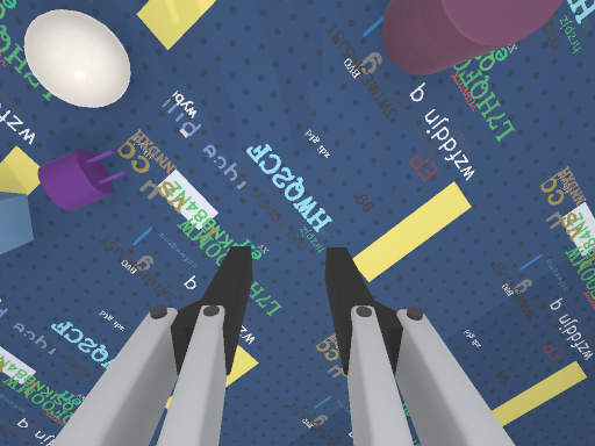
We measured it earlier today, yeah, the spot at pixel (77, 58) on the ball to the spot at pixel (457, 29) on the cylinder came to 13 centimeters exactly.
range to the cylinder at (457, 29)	9.2 centimeters
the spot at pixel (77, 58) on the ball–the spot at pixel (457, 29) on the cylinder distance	13 centimeters
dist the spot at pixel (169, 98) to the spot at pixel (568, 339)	27.9 centimeters
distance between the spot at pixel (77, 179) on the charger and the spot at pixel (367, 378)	14.7 centimeters
